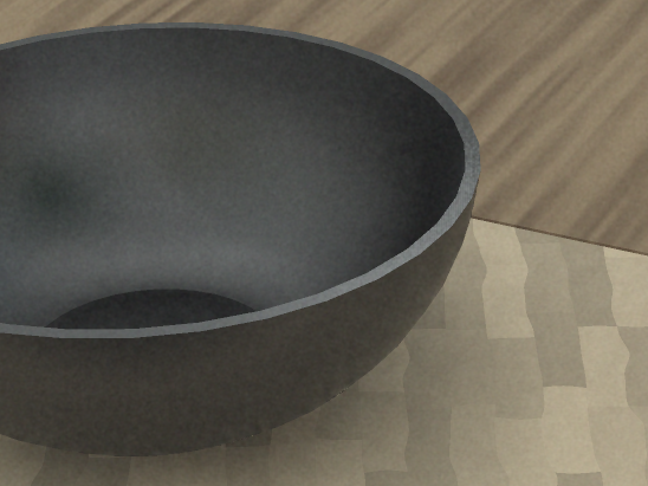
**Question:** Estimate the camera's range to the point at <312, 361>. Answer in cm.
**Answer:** 41.5 cm

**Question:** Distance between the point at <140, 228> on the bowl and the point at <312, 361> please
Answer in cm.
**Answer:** 10.8 cm

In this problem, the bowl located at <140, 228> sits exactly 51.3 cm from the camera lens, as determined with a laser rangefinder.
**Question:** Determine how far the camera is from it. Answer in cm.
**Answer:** 51.3 cm

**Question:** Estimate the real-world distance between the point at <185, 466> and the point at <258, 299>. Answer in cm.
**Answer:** 5.8 cm

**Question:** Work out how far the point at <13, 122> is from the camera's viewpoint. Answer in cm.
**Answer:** 51 cm

